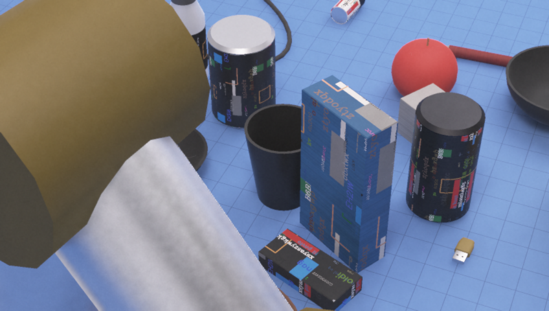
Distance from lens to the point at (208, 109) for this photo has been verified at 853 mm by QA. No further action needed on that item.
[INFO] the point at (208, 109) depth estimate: 853 mm
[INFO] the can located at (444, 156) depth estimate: 694 mm
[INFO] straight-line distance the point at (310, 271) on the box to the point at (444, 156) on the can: 129 mm
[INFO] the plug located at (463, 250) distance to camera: 712 mm
